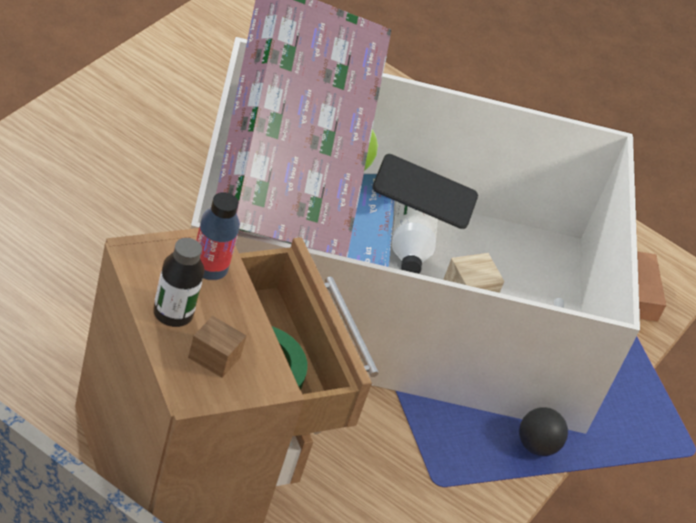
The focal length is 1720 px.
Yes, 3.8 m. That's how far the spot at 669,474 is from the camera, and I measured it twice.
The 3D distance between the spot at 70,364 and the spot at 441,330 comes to 0.58 m.
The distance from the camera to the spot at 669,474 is 3.8 m.
